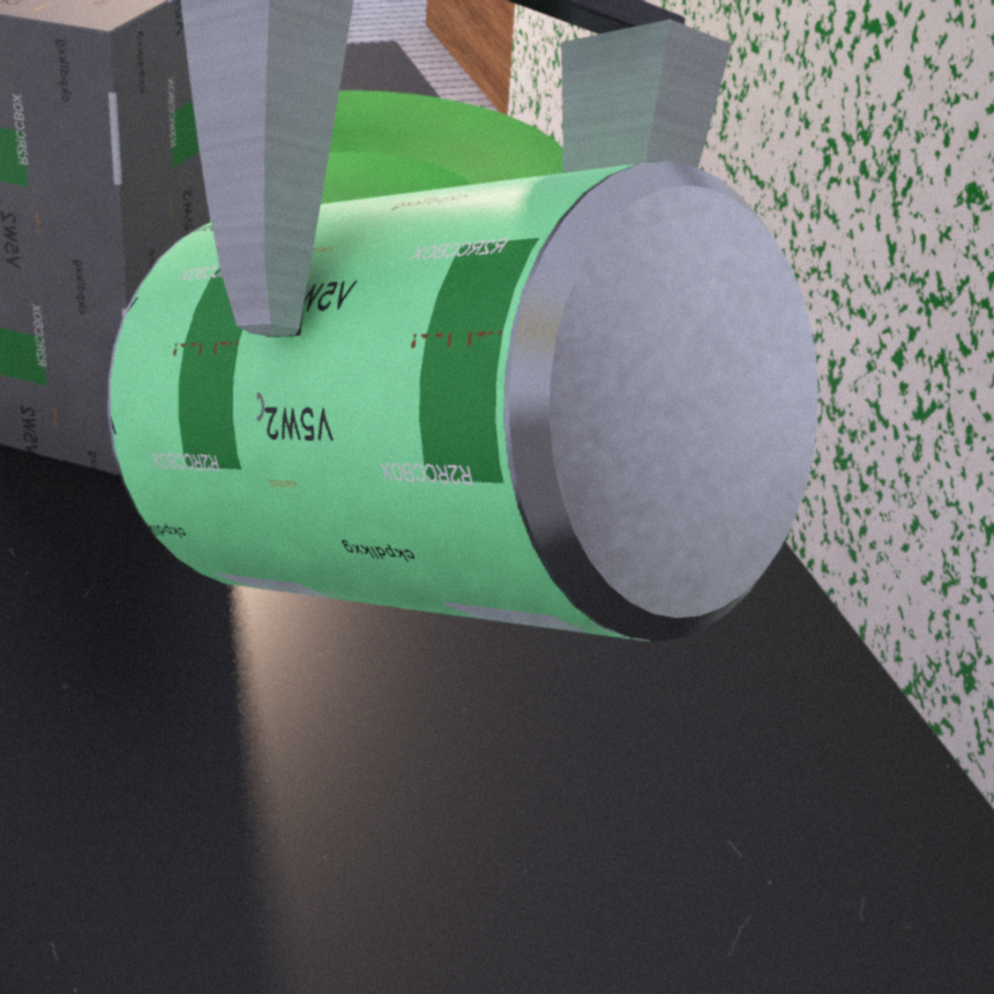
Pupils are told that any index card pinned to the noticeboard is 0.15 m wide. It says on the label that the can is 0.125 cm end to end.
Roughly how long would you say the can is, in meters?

I think there's been a mix-up: it looks like 0.125 m, not 0.125 cm.

